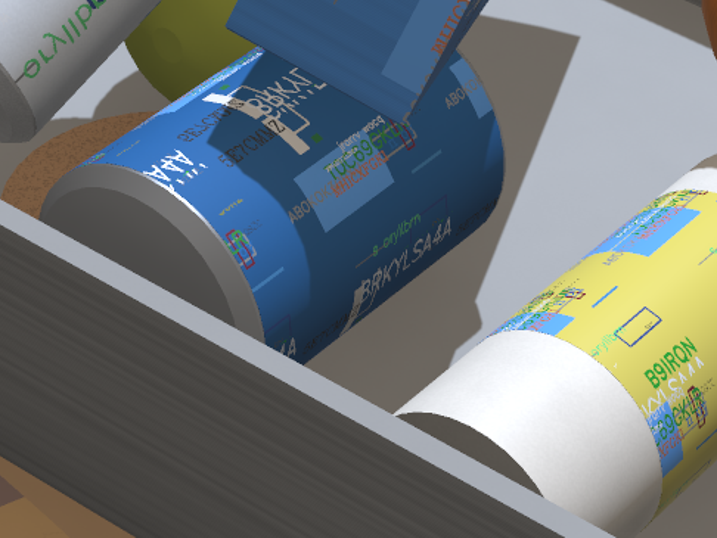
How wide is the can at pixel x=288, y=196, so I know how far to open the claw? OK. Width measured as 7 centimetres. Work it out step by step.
Actual size ≈ 7.0 cm, as given
There's nothing to calculate: the width is 7.0 cm.
